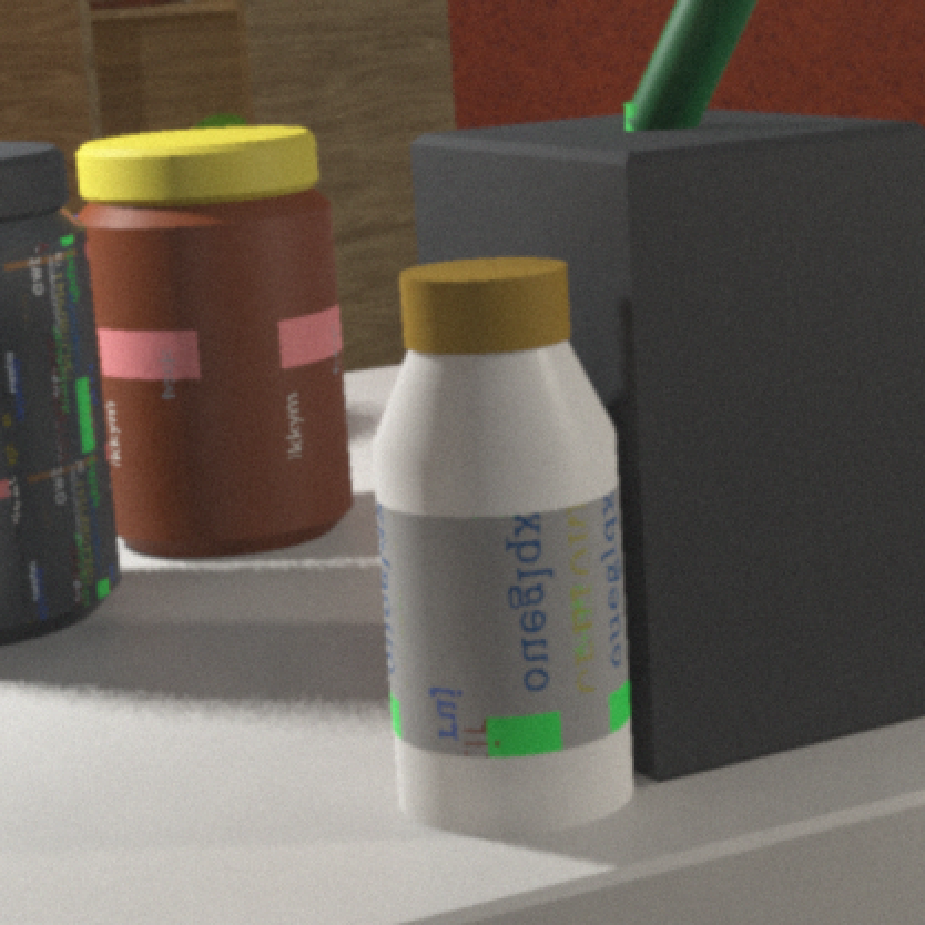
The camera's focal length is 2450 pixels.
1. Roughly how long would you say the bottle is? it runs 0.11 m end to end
0.11 m
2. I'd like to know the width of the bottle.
0.046 m
